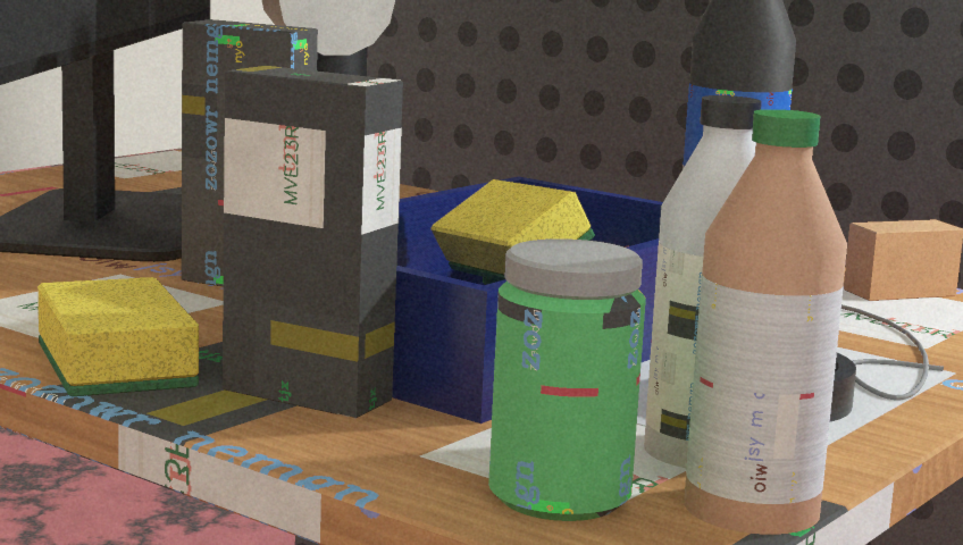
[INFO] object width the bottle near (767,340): 6.4 centimeters
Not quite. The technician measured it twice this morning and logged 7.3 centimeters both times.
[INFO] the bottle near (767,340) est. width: 7.3 centimeters
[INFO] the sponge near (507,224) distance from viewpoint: 117.6 centimeters
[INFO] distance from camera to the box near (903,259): 137.5 centimeters
